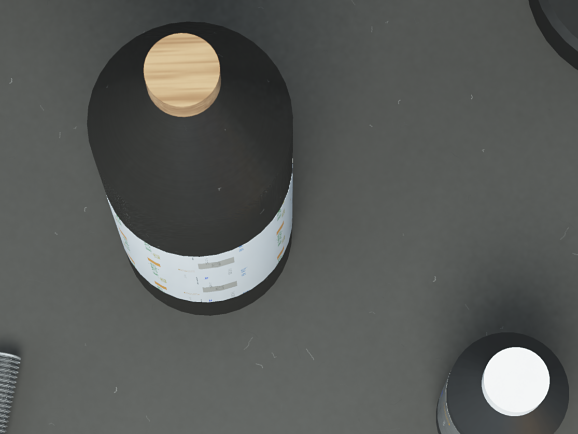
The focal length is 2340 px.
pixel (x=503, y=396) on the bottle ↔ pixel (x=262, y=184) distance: 17 cm
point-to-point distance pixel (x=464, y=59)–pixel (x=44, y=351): 27 cm
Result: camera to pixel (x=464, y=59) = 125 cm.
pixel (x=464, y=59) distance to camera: 125 cm
